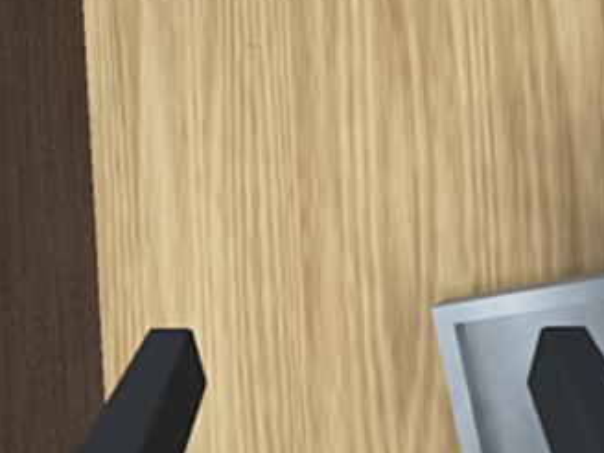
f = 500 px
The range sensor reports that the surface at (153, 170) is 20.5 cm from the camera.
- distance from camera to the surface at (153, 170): 20.5 cm
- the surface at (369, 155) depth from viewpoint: 16.9 cm
